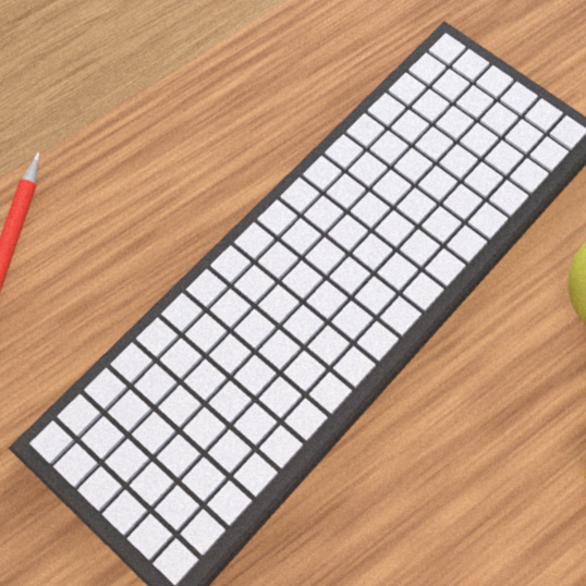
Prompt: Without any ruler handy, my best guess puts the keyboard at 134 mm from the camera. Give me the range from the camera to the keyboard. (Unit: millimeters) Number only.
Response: 590

